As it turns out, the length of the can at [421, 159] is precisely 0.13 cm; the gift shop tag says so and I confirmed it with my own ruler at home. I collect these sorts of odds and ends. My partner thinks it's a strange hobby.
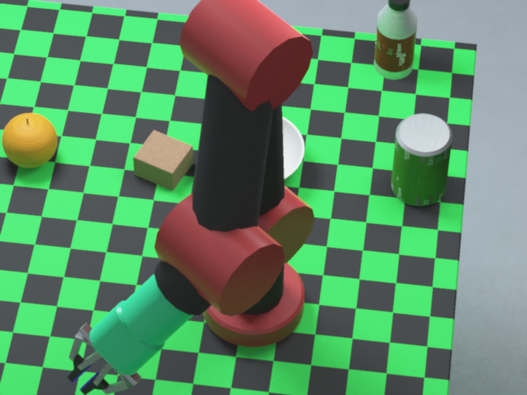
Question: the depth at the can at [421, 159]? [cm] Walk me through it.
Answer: 0.13 cm can't be right, so I'll go by the picture.
True size ≈ 12.5 cm
Endpoints: (415, 204), (426, 114)
Size in pixels = sqrt((426 - 415)^2 + (204 - 114)^2) = 91 px
Focal length ≈ 2060 px
Distance from the camera = focal length * true size / size in pixels = 2060 * 12.5 / 91 = 283.0 cm
